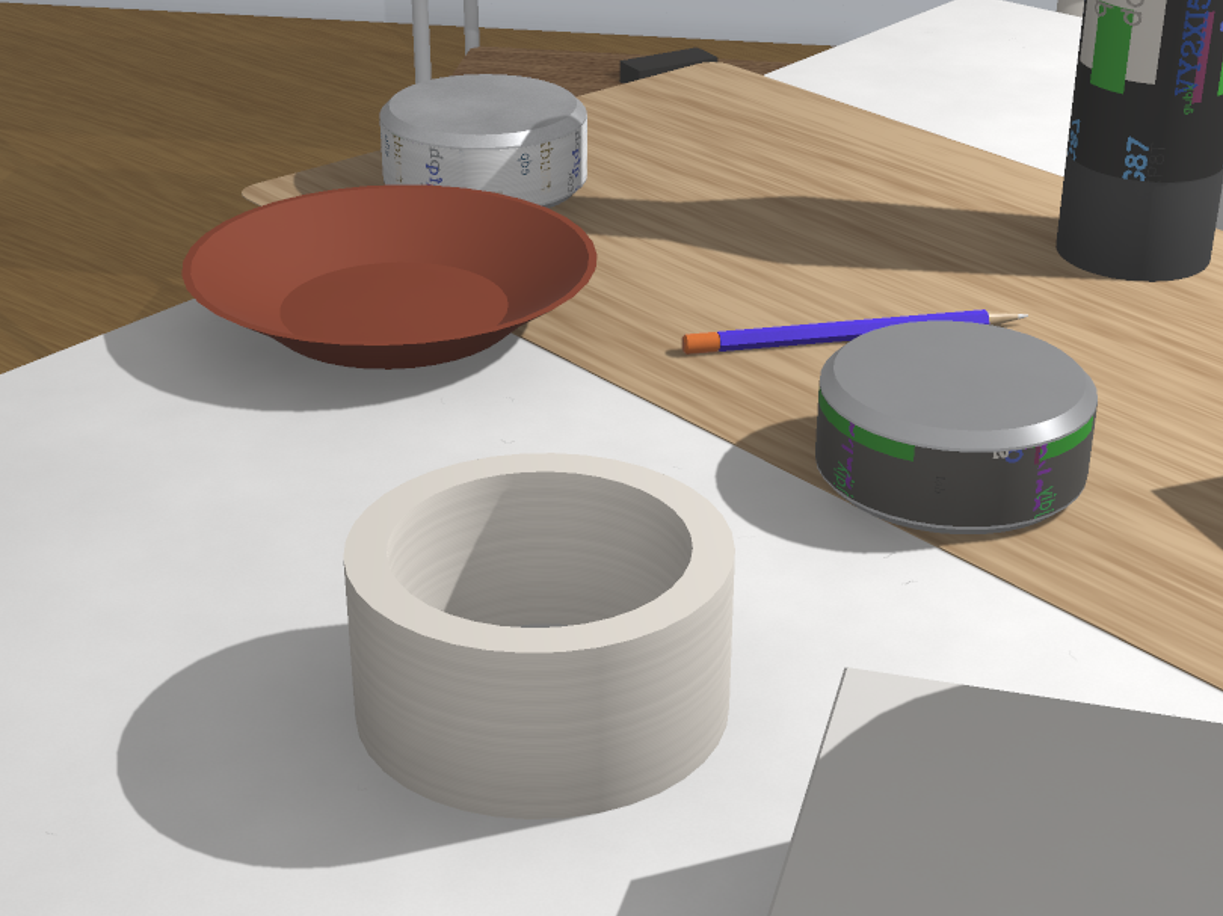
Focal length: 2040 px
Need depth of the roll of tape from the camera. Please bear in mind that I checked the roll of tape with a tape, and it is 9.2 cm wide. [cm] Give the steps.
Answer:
Actual size = 9.2 cm, as given
Endpoints: (349, 636), (731, 636)
Size in the image = 731 - 349 = 382 px
Distance from the camera = focal length * actual size / size in the image = 2040 * 9.2 / 382 = 49.1 cm
